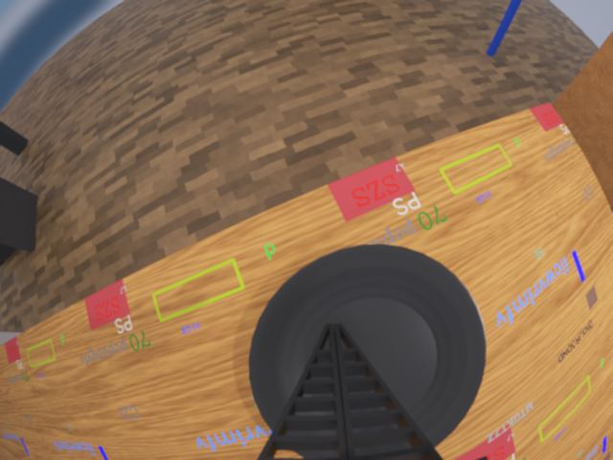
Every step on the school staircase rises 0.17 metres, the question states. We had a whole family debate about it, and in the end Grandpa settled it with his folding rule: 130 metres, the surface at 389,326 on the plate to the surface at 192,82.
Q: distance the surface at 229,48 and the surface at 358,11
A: I'd say 0.945 metres.
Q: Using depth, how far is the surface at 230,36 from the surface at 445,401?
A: Roughly 2.066 metres in a straight line.
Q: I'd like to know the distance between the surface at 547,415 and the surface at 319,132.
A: Straight line: 1.234 metres.
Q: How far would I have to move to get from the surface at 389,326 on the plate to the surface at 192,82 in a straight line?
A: Roughly 1.683 metres. The 130 metres figure must have the wrong number or unit.
